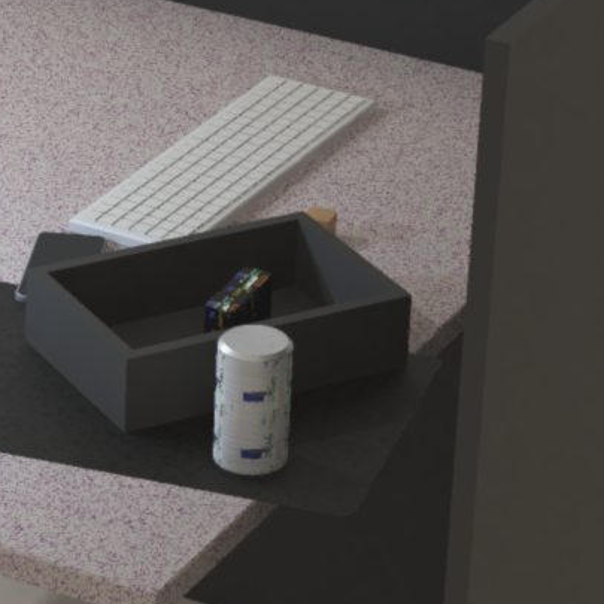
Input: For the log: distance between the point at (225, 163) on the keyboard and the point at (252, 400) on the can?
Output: 0.64 m
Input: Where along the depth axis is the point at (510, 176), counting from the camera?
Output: 2.85 m
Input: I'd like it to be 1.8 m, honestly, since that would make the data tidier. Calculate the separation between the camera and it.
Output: 2.85 m
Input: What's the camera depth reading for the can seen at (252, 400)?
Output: 3.29 m
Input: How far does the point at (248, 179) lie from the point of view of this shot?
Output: 3.85 m
